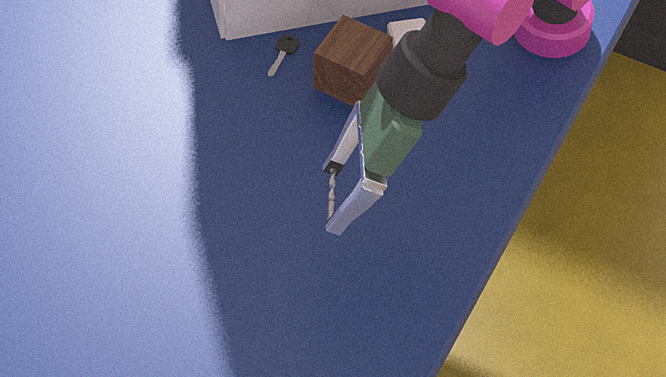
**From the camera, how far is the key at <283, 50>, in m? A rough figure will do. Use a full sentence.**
The key at <283, 50> sits 1.8 m from the camera.

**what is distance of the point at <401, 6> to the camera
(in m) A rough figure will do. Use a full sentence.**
The z-distance from the camera to the point at <401, 6> is 1.8 m.

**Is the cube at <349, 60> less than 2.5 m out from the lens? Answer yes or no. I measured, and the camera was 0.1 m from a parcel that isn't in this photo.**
yes

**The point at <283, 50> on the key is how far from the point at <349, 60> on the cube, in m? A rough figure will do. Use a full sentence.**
Measured point to point, the point at <349, 60> on the cube and the point at <283, 50> on the key are 0.1 m apart.

